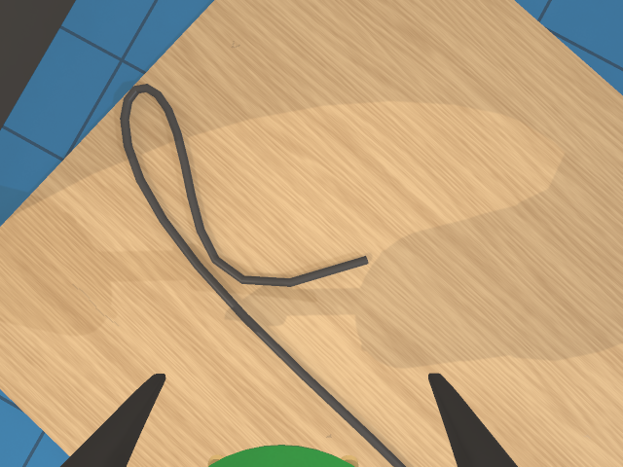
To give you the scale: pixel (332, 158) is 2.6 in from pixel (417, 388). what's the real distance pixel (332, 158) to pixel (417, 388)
2.6 in
